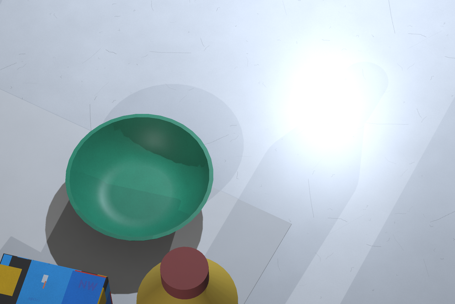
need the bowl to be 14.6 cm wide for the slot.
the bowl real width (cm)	10.7
